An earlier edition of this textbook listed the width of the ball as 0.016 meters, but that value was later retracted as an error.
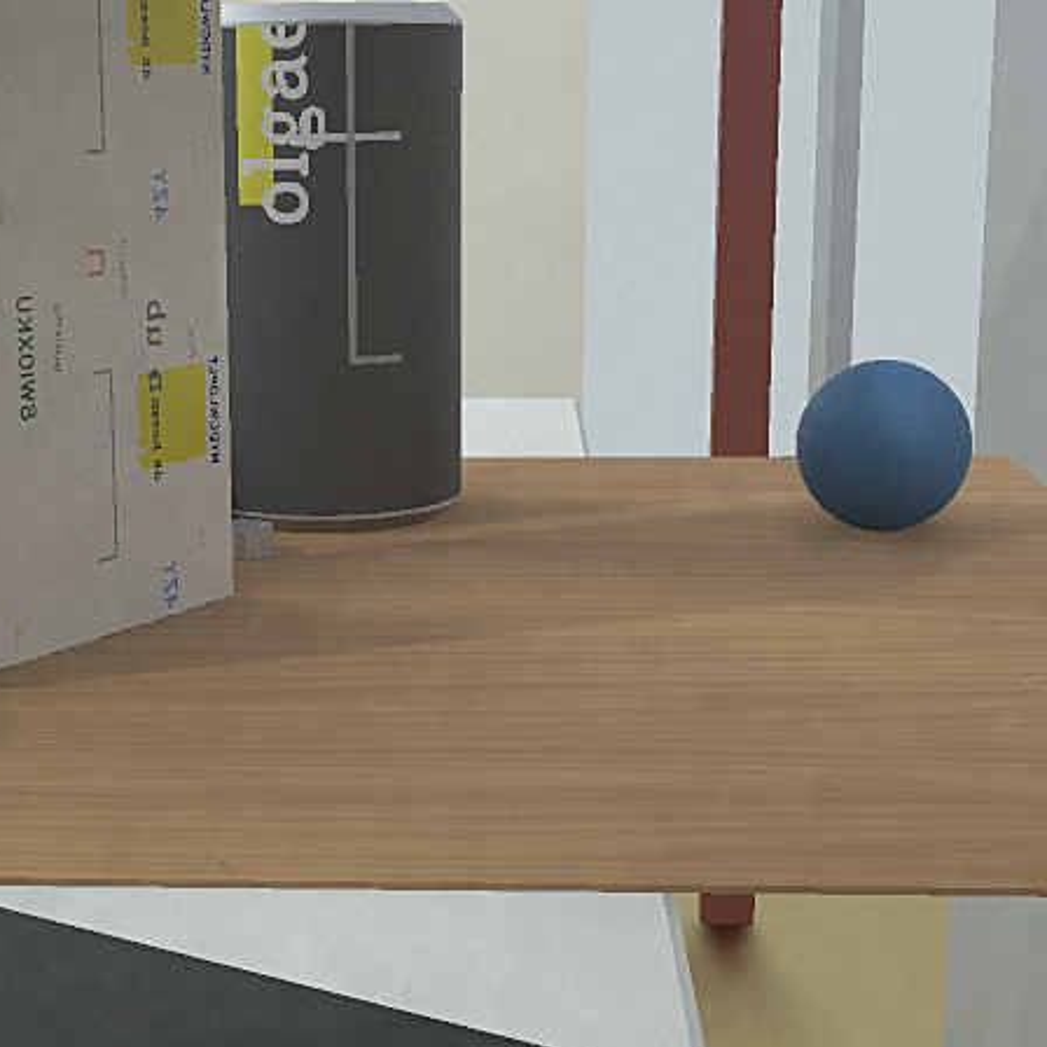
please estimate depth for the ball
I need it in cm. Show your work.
Actual size ≈ 3.9 cm
Edges: (795, 445), (971, 445)
Size in pixels = 971 - 795 = 176 px
Focal length ≈ 2270 px
Distance = focal length * actual size / size in pixels = 2270 * 3.9 / 176 = 50.3 cm
